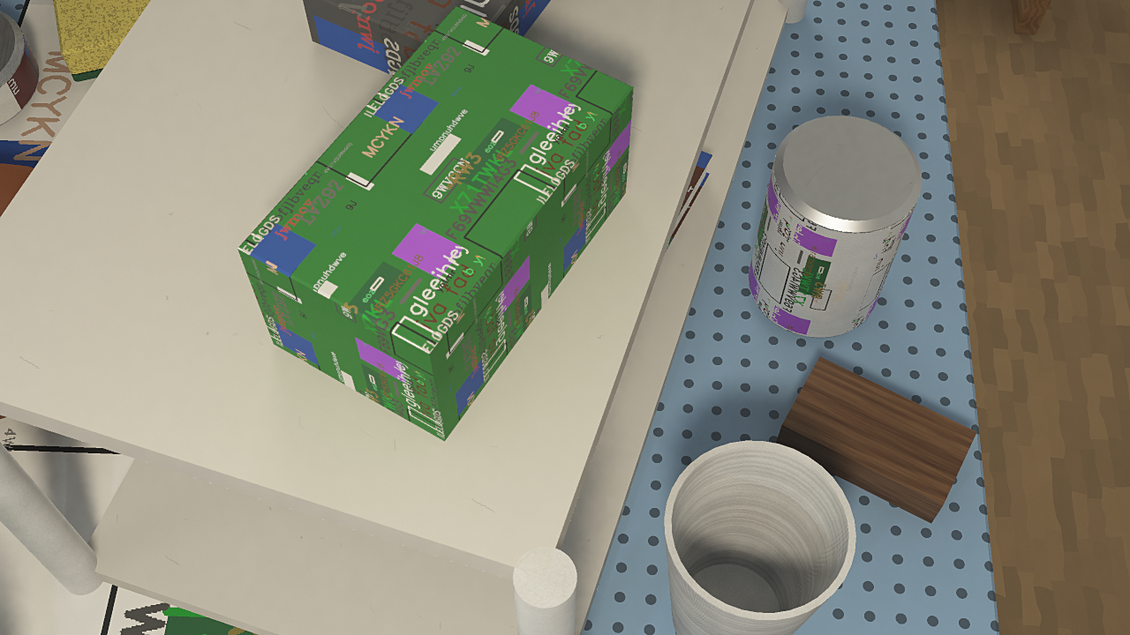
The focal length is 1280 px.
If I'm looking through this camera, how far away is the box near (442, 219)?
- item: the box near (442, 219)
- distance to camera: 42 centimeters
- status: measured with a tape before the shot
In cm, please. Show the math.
Depth = 42.0 cm (your figure)
There's nothing to calculate: the depth is 42.0 cm.
